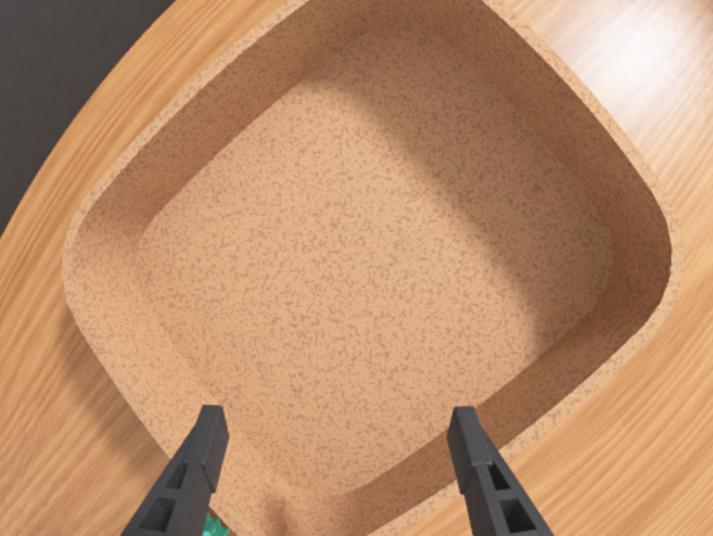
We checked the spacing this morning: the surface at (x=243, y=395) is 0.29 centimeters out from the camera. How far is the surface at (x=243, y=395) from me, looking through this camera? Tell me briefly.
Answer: That 0.29 centimeters doesn't fit this picture. I'd estimate 24.2 centimeters.
